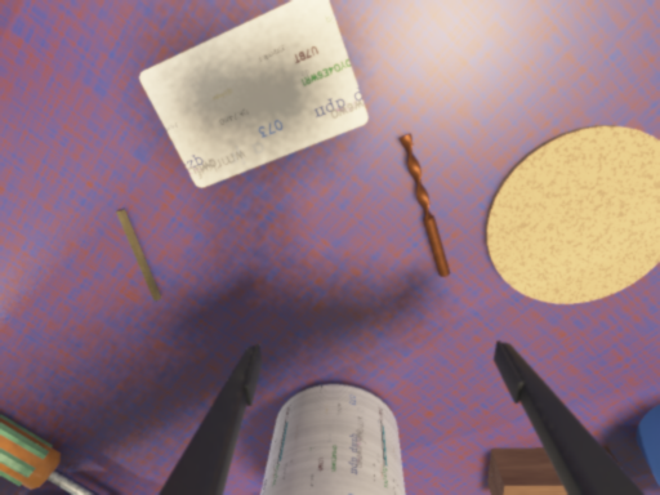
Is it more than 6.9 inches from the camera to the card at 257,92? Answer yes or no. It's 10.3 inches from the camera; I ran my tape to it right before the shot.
yes

